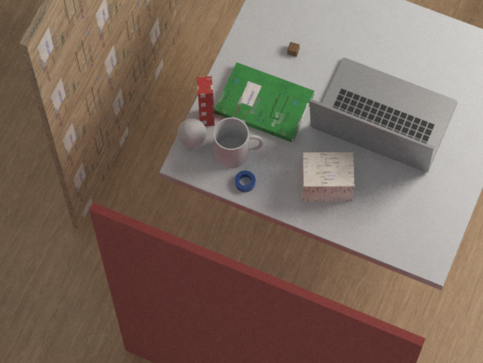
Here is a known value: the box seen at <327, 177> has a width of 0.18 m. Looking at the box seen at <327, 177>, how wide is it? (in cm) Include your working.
Real span ≈ 18.0 cm (given)
No estimate is needed, so the answer is 18.0 cm.
